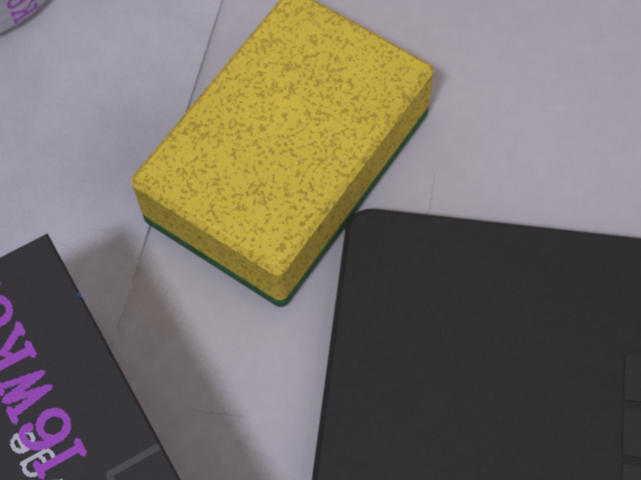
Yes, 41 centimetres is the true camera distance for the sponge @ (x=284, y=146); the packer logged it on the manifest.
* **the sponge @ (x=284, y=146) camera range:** 41 centimetres
